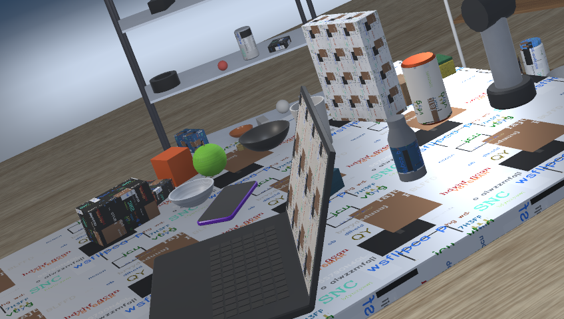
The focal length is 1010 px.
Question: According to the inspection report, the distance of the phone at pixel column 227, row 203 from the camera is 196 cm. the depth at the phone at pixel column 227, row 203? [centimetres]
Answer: 196 cm.

